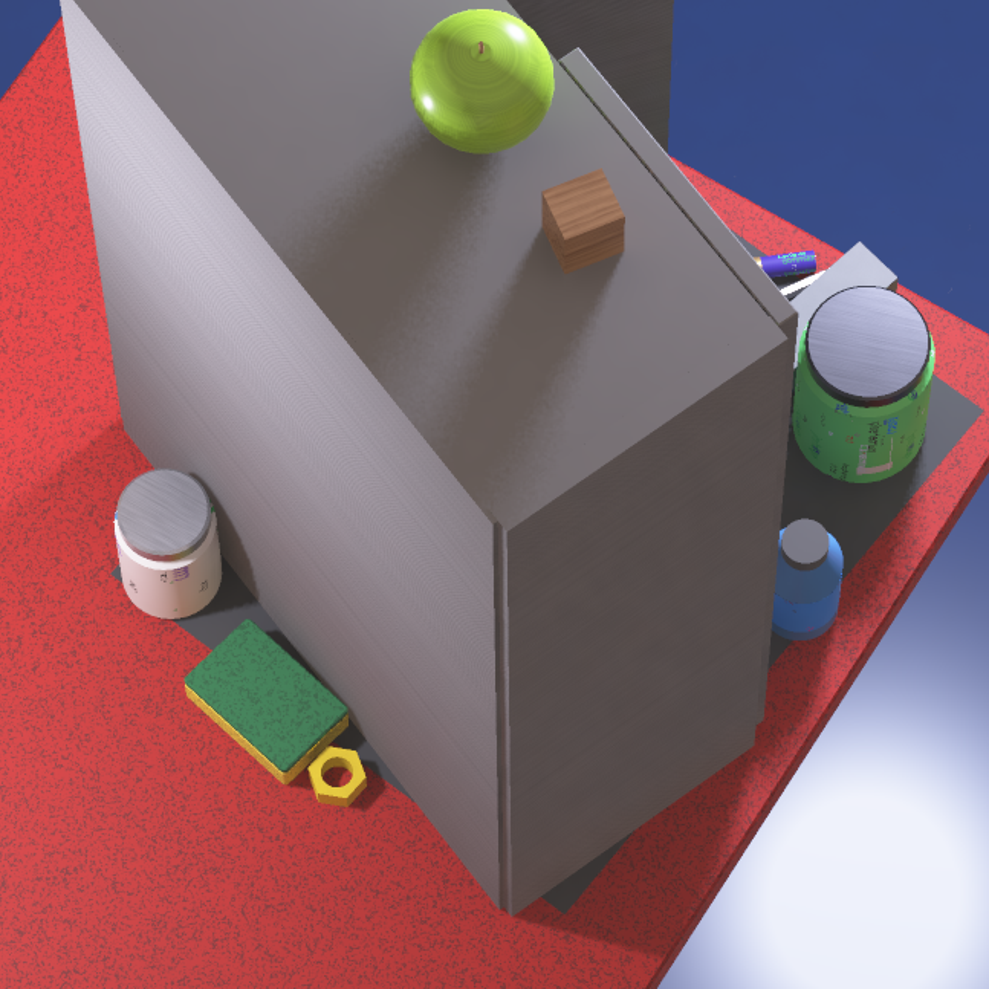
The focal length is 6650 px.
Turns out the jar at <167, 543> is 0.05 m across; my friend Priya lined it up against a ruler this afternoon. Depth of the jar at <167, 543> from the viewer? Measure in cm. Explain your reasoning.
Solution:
Real size ≈ 5.0 cm (your figure)
Edges: (117, 551), (217, 536)
Size in pixels = √((217 − 117)² + (551 − 536)²) = 101 px
Depth = focal length × real size ÷ size in pixels = 6650 × 5.0 ÷ 101 = 329.2 cm
